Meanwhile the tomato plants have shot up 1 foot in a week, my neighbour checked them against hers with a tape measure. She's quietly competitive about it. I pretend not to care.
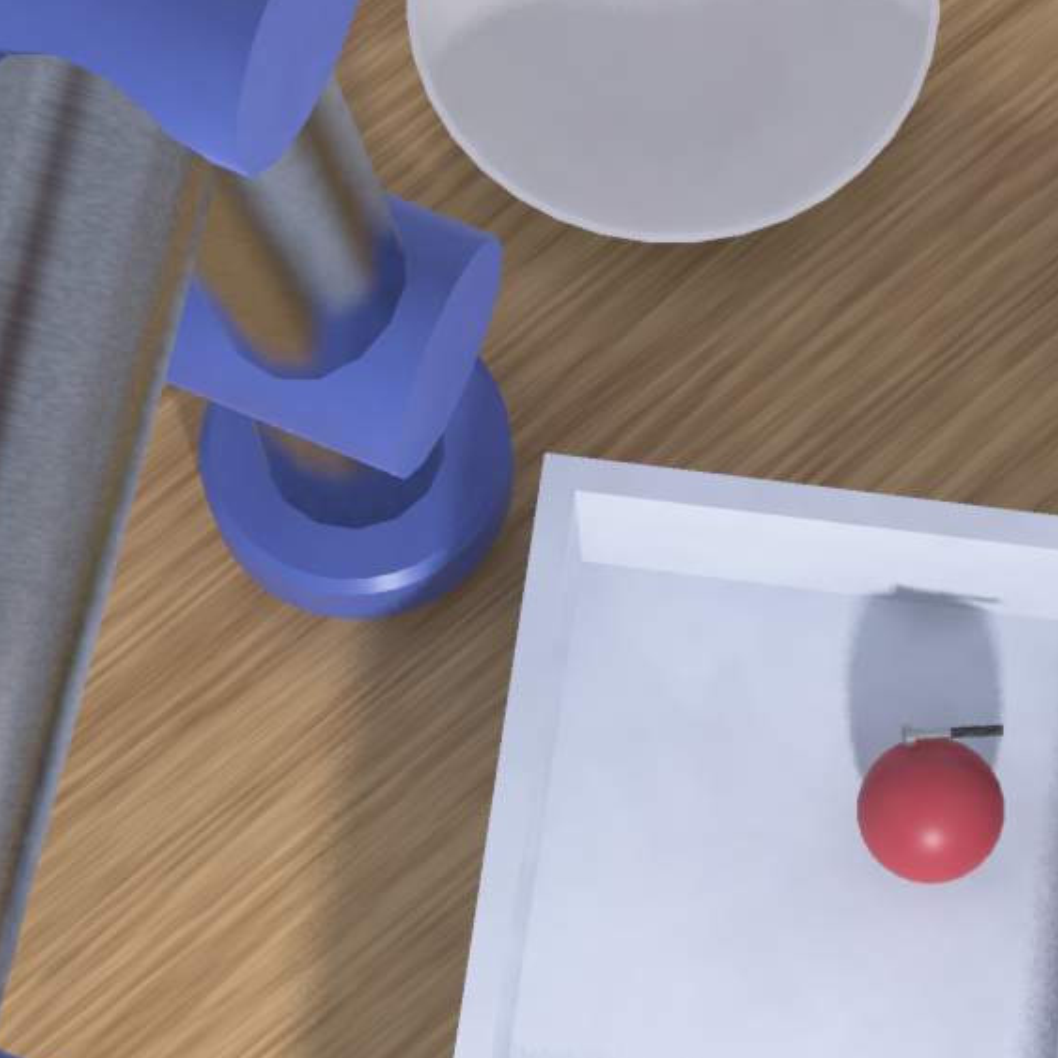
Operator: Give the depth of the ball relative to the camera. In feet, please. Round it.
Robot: 5
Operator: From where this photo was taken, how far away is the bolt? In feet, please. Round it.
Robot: 5
